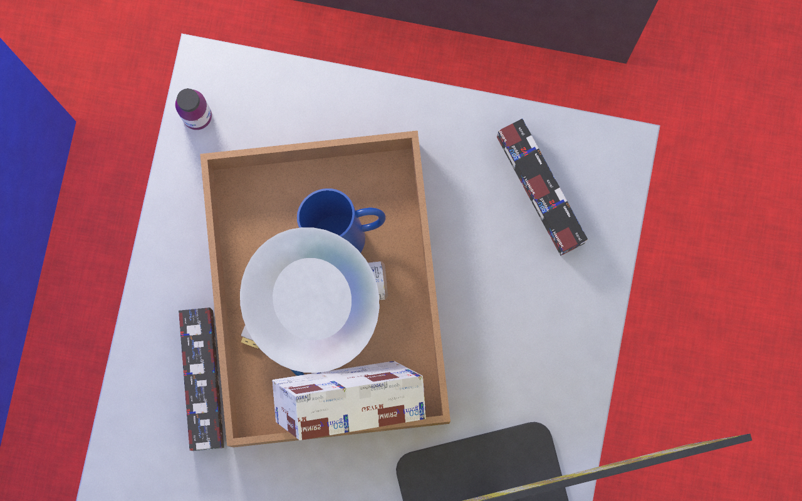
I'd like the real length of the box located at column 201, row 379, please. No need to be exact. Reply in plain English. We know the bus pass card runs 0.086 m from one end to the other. The longest visible dimension of the box located at column 201, row 379 is 0.2 m.
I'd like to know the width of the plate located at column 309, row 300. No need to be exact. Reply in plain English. The span of the plate located at column 309, row 300 from edge to edge is 0.2 m.
